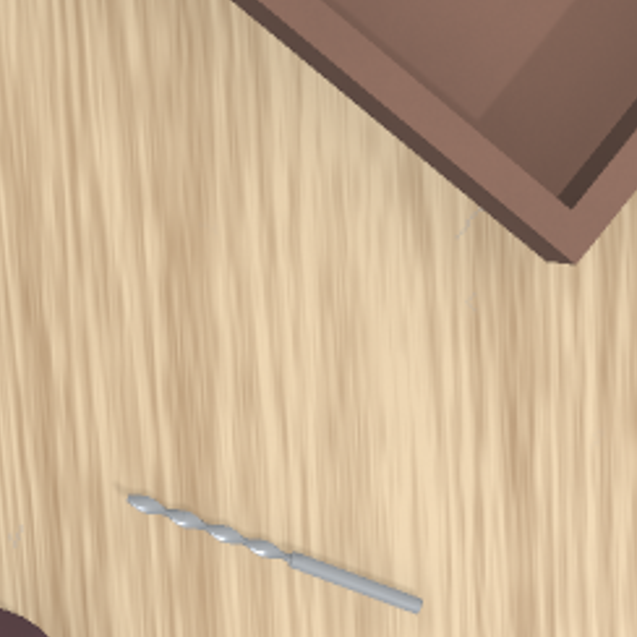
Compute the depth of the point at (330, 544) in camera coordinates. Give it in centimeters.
23.5 centimeters
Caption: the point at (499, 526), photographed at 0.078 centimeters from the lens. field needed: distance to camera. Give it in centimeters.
Roughly 23.7 centimeters. The 0.078 centimeters figure must have the wrong number or unit.
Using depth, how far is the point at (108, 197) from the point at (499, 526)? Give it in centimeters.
9.6 centimeters
